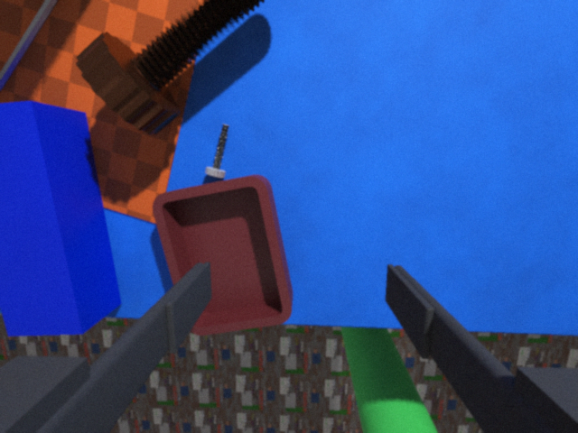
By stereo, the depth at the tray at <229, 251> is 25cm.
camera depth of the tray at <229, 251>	25cm
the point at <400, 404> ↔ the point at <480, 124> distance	46cm
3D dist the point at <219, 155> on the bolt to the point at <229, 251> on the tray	8cm
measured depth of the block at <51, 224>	20cm
